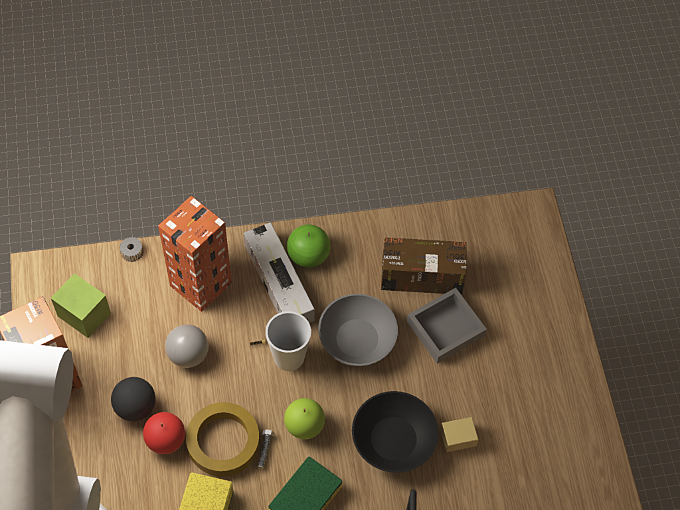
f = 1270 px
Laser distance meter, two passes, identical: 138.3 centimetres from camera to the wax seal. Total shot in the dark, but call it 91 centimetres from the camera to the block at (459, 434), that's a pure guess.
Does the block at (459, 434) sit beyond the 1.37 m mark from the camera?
yes
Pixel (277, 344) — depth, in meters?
1.98 m
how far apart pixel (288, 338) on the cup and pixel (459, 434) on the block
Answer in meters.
0.3 m
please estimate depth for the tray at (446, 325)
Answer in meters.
2.02 m
